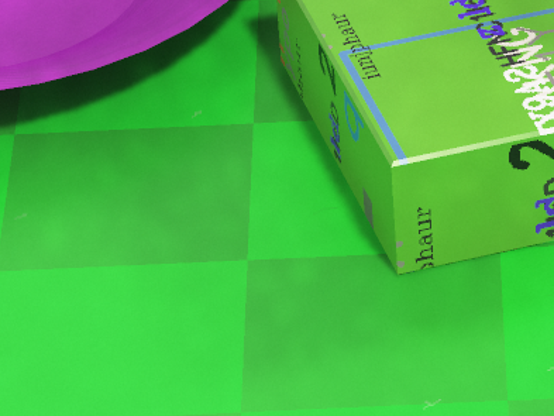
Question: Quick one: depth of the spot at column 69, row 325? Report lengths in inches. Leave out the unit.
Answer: 31.2

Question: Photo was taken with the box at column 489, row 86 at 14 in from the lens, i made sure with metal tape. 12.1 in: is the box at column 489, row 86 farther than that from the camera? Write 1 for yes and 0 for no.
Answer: 1

